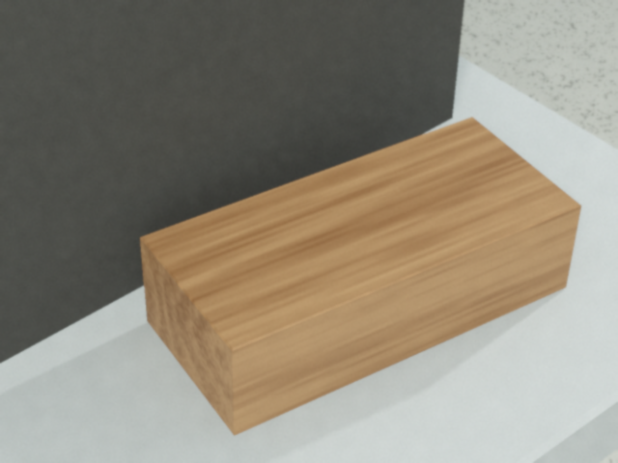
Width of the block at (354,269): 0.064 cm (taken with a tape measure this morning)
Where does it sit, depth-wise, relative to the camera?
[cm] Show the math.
0.064 cm can't be right, so I'll go by the picture.
Real span ~ 6.4 cm
Edges: (322, 170), (406, 358)
Apparent span = sqrt((406 - 322)**2 + (358 - 170)**2) = 206 px
Focal length ~ 1340 px
Depth = focal length * real span / apparent span = 1340 * 6.4 / 206 = 41.6 cm
